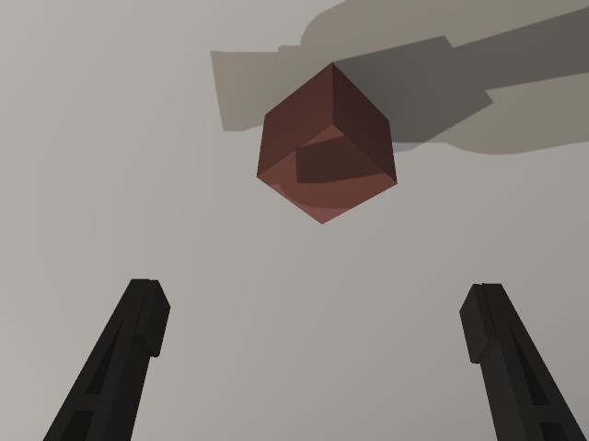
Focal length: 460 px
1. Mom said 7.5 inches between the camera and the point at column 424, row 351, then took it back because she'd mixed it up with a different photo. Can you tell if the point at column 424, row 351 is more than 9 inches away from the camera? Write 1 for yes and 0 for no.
1
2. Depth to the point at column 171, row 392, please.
14.6 inches
